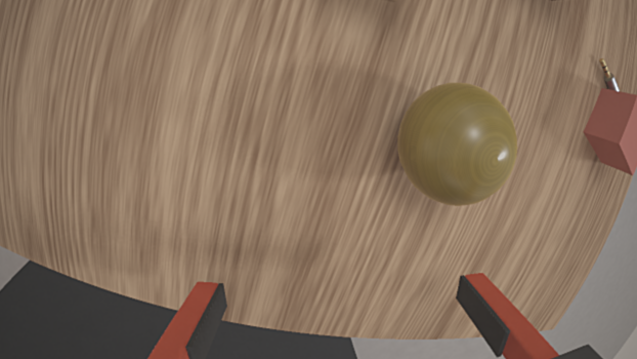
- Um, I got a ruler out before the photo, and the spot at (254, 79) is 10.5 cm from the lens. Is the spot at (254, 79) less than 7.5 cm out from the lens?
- no
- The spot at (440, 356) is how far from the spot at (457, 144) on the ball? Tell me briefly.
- It comes to 149.3 cm.
